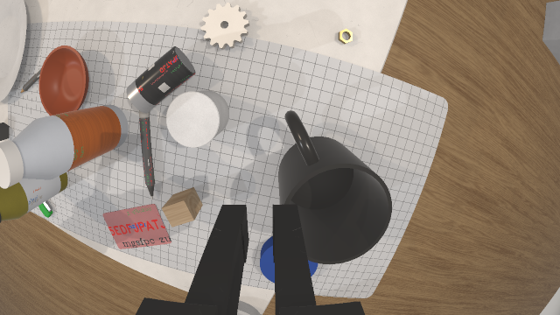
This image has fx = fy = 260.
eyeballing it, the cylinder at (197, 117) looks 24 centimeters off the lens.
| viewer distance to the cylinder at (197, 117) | 19.6 centimeters |
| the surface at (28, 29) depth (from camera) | 20 centimeters |
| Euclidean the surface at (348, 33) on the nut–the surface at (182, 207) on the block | 23 centimeters |
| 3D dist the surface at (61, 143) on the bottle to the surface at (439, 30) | 136.8 centimeters |
